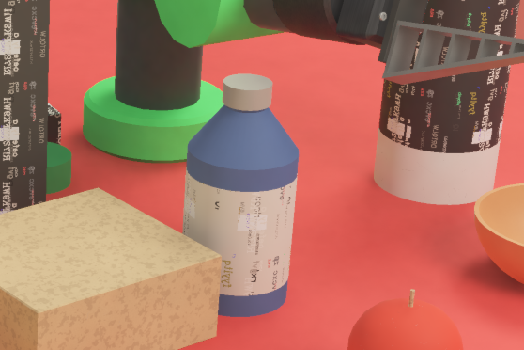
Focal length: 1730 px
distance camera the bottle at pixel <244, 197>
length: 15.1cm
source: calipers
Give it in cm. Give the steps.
True size: about 15.1 cm (given)
Edges: (230, 316), (249, 74)
Size in pixels = sqrt((249 - 230)^2 + (316 - 74)^2) = 243 px
Distance from the camera = focal length * true size / size in pixels = 1730 * 15.1 / 243 = 107.5 cm
